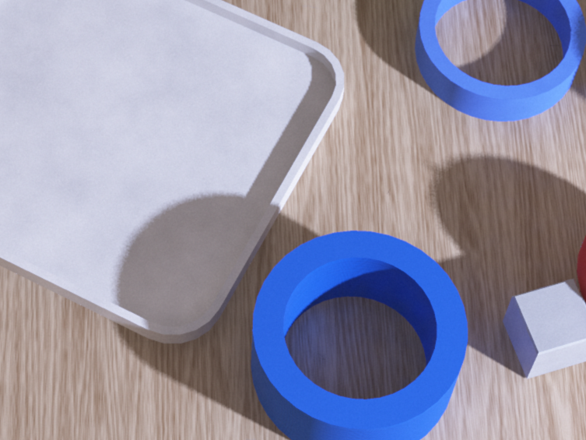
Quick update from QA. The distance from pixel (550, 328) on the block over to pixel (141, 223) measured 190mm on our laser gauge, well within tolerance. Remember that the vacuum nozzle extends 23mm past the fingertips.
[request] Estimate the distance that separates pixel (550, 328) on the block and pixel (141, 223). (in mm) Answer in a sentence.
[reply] The 3D distance between pixel (550, 328) on the block and pixel (141, 223) comes to 190 millimetres.
